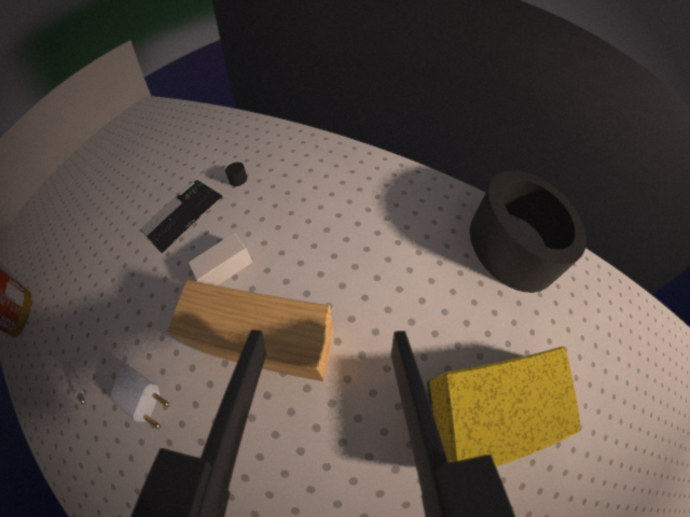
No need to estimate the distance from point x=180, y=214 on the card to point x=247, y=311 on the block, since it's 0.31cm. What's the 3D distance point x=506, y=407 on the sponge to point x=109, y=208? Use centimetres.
I'd say 44.3cm.

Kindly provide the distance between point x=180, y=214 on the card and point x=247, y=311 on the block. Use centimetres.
That 0.31cm doesn't fit this picture. I'd estimate 17.2cm.

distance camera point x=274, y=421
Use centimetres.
15.9cm.

